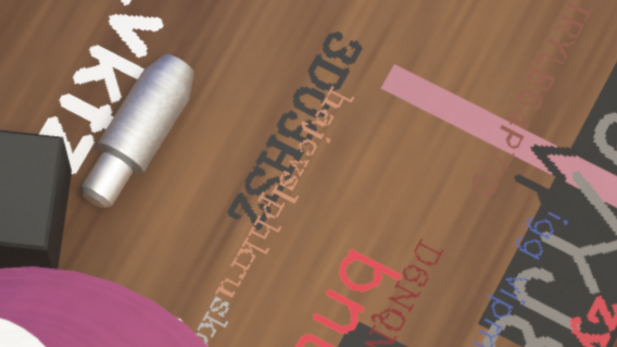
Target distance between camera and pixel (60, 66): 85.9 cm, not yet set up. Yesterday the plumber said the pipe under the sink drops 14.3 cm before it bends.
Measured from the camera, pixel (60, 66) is 71.7 cm away.
